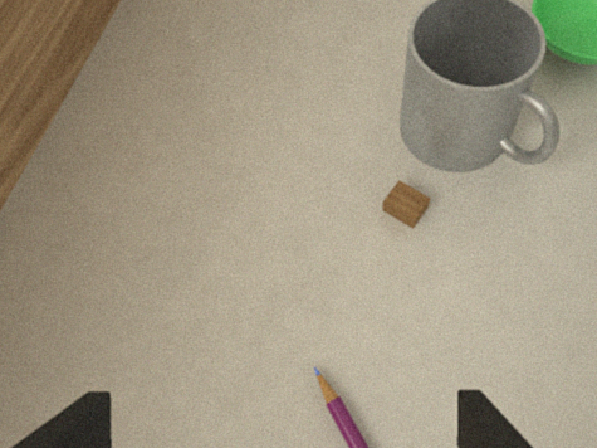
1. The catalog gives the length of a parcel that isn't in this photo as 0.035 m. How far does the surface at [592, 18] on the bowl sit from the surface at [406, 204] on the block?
0.261 m.
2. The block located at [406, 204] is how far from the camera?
0.403 m.
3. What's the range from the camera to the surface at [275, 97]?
0.477 m.
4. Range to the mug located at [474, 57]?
0.431 m.
